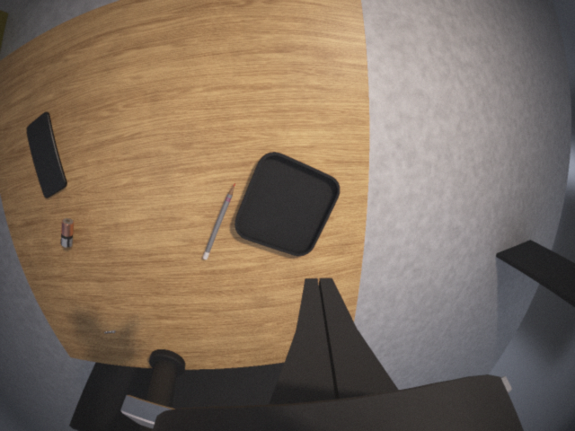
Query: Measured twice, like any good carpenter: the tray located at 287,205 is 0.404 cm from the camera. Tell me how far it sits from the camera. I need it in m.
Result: That 0.404 cm doesn't fit this picture. I'd estimate 0.404m.
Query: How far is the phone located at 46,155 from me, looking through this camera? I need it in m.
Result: 0.285m or so.
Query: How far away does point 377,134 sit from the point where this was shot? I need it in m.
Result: Approximately 1.132m.
